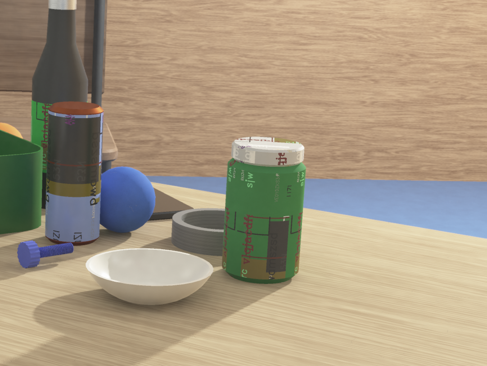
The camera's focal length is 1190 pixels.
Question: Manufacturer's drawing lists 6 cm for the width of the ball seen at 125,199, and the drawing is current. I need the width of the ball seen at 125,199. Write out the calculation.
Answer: Real size ≈ 6.0 cm (as stated)
So the width is 6.0 cm.
